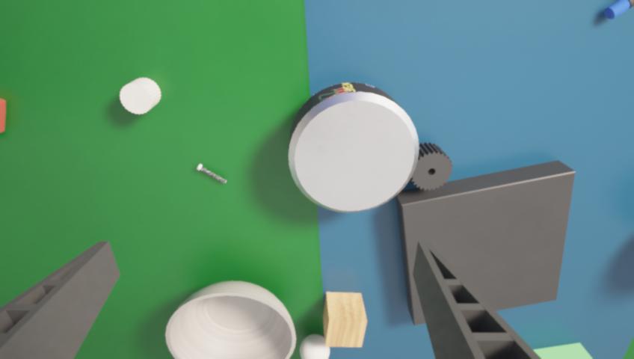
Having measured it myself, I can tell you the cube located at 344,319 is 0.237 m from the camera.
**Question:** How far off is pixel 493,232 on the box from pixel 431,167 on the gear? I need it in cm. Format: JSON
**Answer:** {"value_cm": 6.2}

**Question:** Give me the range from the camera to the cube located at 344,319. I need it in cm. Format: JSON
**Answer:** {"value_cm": 23.7}

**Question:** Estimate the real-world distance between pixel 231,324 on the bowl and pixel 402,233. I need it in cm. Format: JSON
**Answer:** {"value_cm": 14}

